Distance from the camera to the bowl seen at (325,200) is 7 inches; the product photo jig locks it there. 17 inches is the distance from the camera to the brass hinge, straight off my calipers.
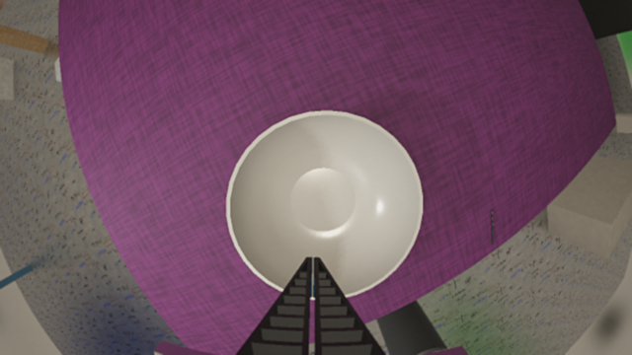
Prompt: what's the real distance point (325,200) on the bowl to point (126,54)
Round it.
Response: 9 inches

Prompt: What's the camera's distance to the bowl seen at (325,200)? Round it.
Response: 7 inches.

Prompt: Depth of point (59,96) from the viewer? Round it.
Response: That's 29 inches.

